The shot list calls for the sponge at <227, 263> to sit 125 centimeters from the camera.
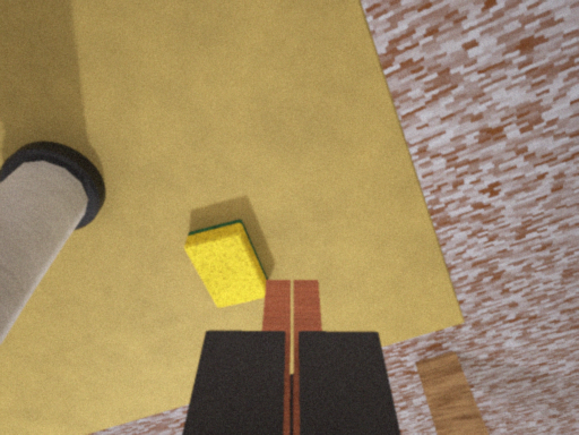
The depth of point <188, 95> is 36 centimeters.
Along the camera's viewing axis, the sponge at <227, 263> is 44 centimeters out.
